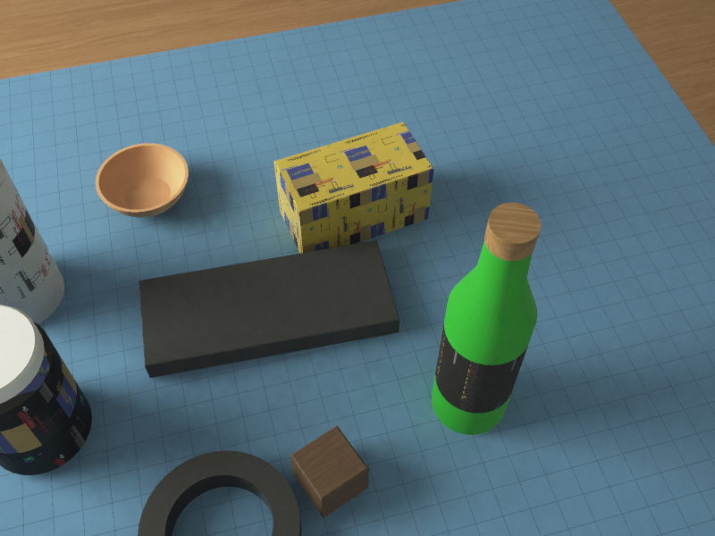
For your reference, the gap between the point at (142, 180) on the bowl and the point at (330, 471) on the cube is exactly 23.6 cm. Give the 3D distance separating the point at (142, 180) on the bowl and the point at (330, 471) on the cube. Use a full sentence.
The Euclidean distance from the point at (142, 180) on the bowl to the point at (330, 471) on the cube measures 23.6 cm.

